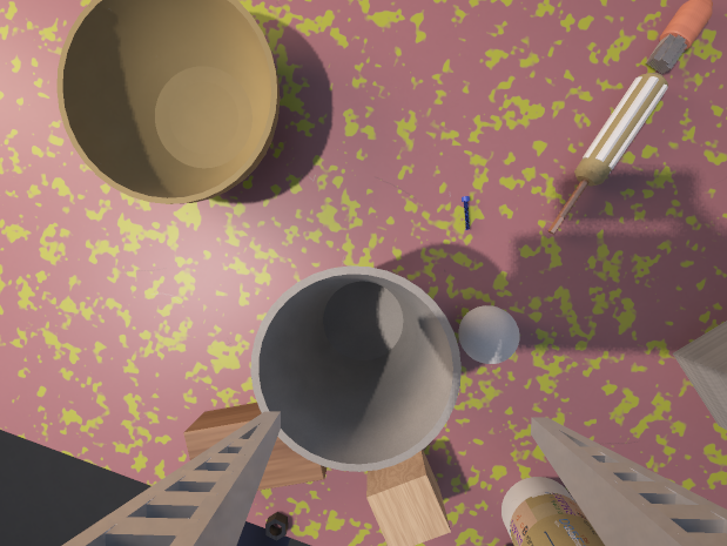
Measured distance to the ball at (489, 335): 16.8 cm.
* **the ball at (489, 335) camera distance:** 16.8 cm
